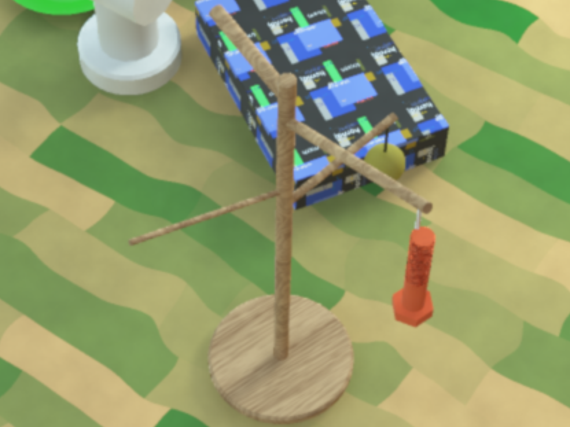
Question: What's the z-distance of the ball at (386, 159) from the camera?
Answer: Approx. 1.5 m

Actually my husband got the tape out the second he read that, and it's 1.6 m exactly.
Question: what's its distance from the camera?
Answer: 1.6 m

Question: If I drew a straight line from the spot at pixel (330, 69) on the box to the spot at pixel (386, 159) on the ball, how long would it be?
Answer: Approx. 0.4 m

